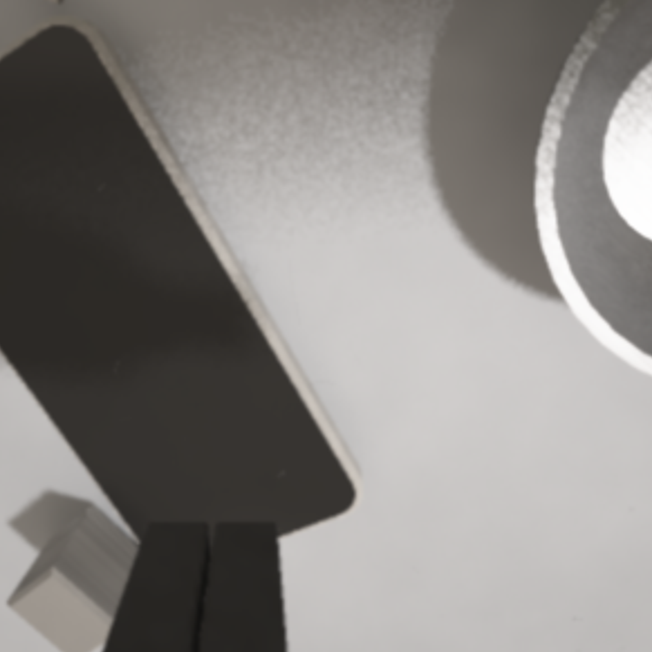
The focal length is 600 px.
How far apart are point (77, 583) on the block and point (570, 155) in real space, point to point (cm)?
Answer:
16.4
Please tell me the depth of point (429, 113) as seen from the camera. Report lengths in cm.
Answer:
13.6
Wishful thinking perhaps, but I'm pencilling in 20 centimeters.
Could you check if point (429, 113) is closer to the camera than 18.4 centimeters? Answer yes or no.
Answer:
Yes
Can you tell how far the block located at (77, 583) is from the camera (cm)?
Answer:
16.4
